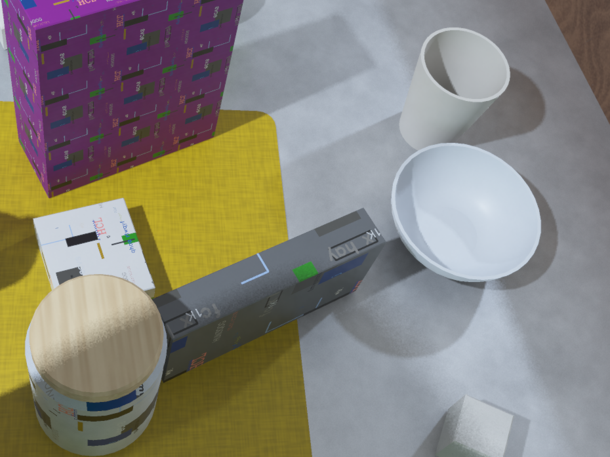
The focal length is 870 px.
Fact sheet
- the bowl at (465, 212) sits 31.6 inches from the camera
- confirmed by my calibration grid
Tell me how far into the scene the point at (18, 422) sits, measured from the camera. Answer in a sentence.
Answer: It's 24.8 inches away.
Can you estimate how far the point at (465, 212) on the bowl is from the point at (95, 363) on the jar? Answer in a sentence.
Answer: It comes to 15.8 inches.
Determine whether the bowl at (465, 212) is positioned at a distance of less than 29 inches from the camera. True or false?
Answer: false
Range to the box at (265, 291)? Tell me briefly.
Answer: Depth: 24.5 inches.
